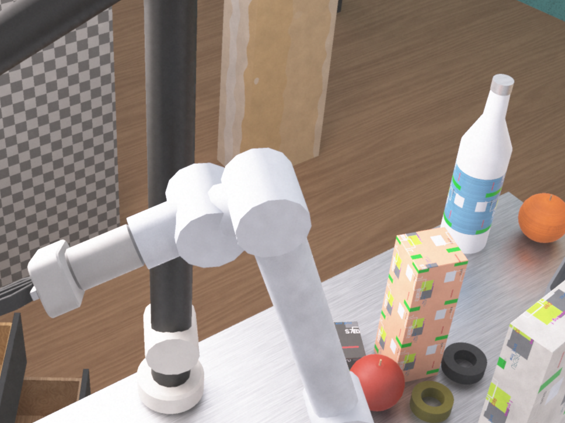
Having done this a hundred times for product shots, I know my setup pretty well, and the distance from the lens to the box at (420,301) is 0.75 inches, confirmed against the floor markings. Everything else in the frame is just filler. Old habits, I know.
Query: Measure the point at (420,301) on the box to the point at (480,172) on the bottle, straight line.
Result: 11.7 inches
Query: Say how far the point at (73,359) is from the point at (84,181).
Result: 18.3 inches
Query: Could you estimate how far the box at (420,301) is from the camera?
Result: That 0.75 inches doesn't fit this picture. I'd estimate 50.7 inches.
